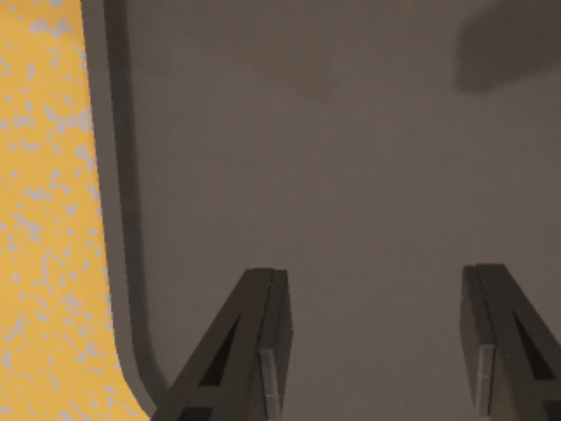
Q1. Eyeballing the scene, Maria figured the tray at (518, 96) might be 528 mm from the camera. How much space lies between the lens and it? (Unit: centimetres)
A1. The camera is 14.7 cm from the tray at (518, 96).

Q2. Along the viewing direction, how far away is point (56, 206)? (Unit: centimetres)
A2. Estimated at 23.1 cm.

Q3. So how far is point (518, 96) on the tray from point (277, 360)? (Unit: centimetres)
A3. Somewhere around 8.8 cm.

